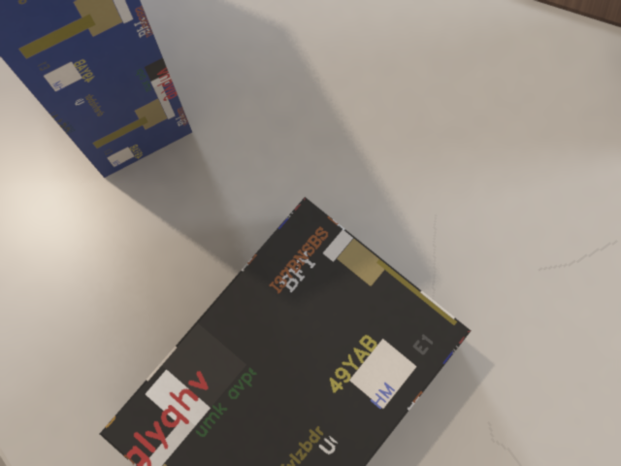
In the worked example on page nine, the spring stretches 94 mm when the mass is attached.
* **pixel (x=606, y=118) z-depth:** 265 mm
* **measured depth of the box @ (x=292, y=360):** 220 mm
